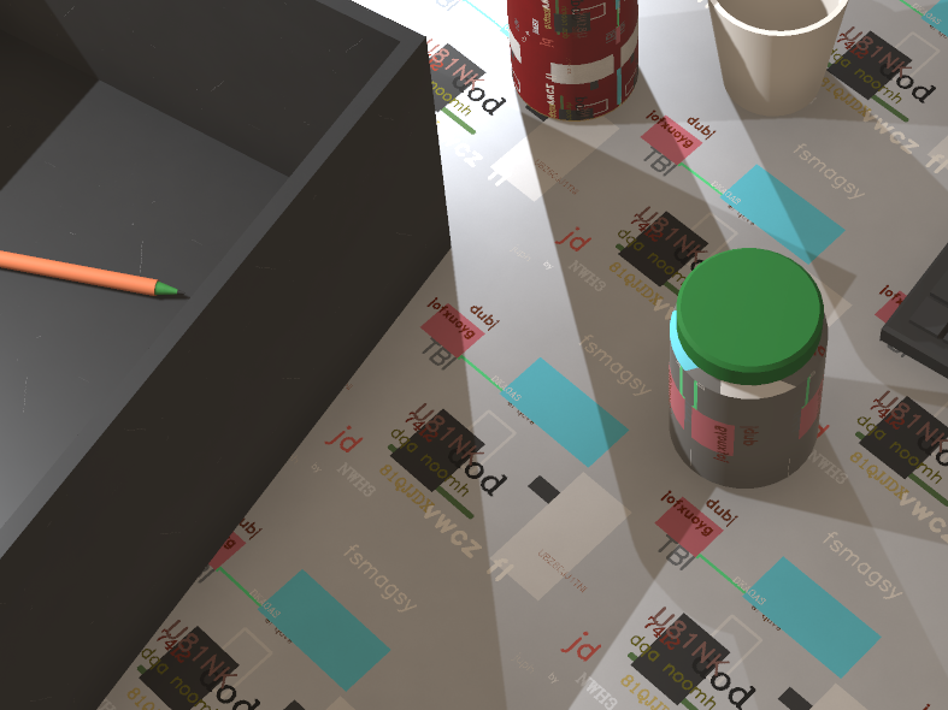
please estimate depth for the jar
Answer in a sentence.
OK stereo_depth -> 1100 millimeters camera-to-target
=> The jar has a depth from the camera of 1100 millimeters.
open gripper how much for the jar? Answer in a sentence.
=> Measured across, the jar comes to 67 millimeters.
